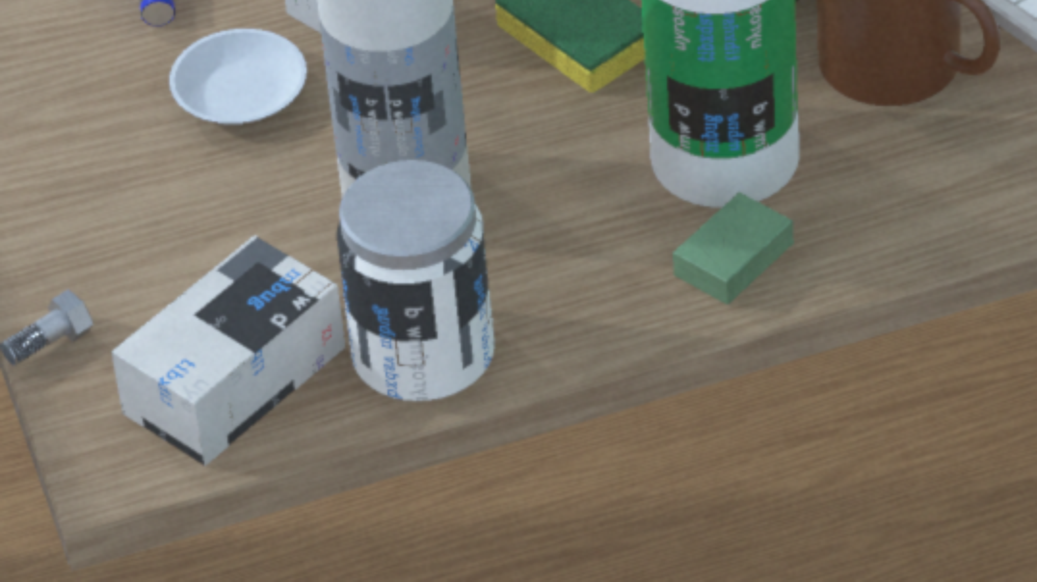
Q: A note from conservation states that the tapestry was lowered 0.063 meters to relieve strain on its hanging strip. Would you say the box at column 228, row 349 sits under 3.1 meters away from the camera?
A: yep
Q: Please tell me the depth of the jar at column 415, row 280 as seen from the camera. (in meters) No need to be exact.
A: 2.5
